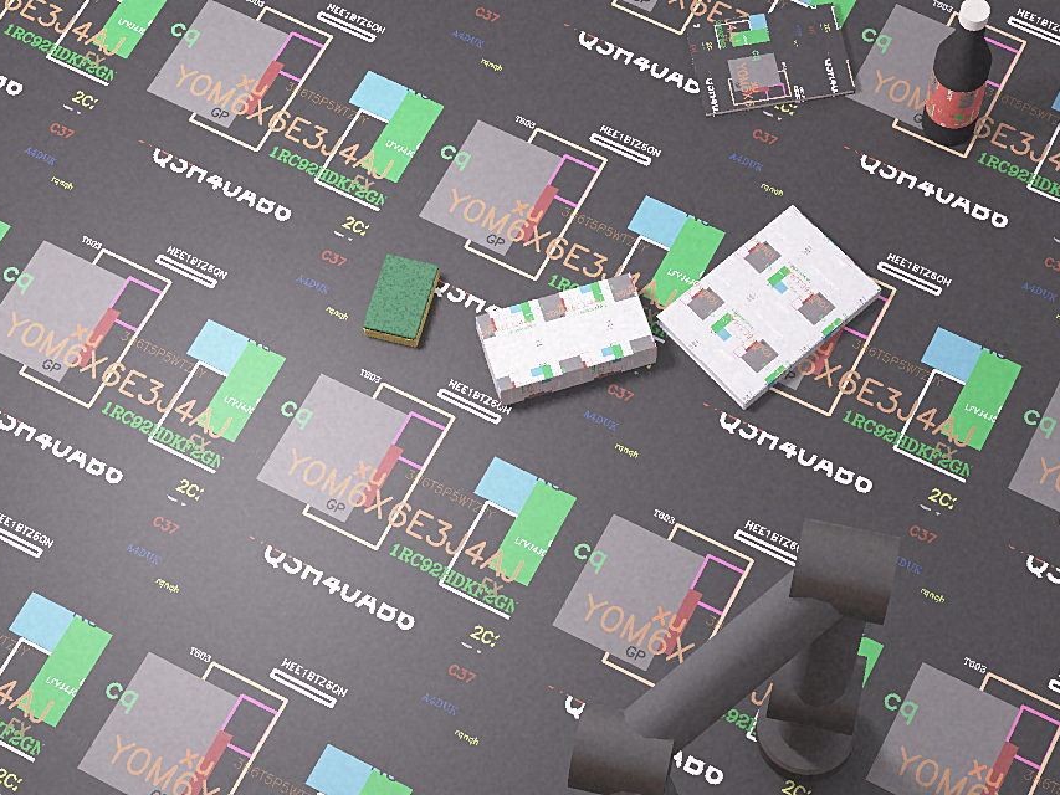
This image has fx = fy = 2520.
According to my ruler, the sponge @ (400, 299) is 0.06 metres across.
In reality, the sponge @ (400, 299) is 0.06 metres wide.
